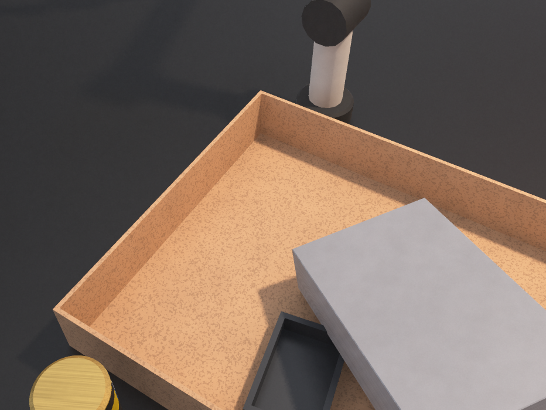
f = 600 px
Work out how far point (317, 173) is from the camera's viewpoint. 807 millimetres.
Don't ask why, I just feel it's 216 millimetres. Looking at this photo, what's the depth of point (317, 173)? 807 millimetres.
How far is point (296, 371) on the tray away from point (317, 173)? 288 millimetres.
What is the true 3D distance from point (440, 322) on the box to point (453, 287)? 45 millimetres.
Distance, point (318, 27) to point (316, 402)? 443 millimetres.
